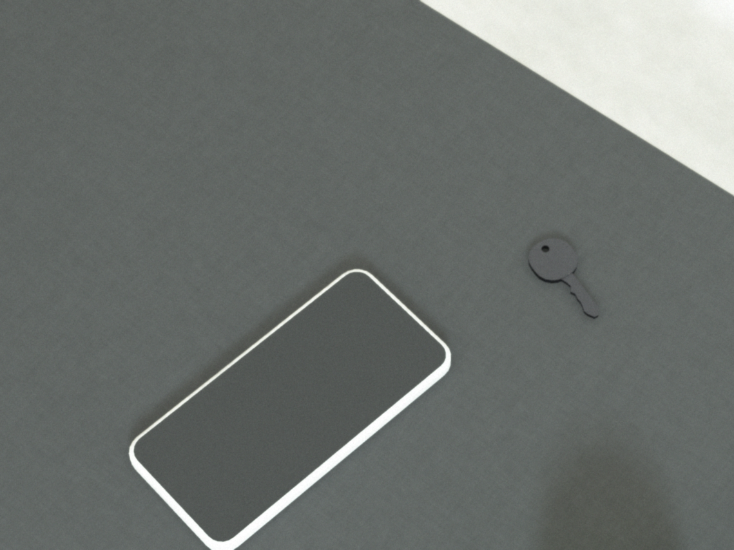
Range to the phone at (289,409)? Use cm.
Approx. 93.2 cm.
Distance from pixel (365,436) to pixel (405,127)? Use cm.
Approx. 17.8 cm.
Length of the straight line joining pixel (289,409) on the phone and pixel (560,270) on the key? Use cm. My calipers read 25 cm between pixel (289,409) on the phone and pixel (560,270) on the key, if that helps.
25 cm.
